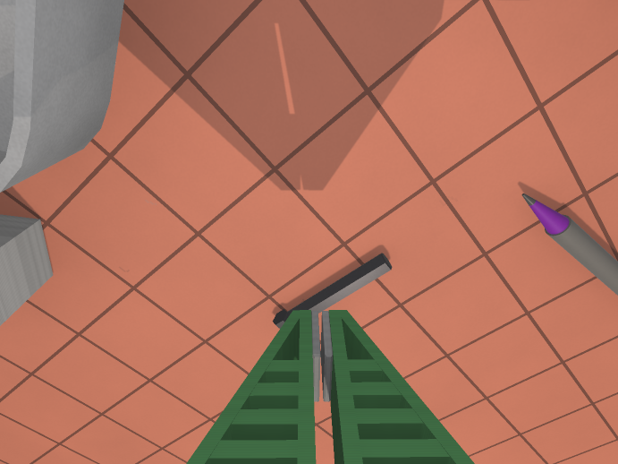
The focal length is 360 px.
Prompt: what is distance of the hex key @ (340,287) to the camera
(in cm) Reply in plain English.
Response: Close to 13.7 centimetres.

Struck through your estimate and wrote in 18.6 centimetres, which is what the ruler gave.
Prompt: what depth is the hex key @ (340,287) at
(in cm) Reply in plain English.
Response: I'll go with the given 18.6 centimetres.

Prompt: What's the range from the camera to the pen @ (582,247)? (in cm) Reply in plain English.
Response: That's 17.2 centimetres.

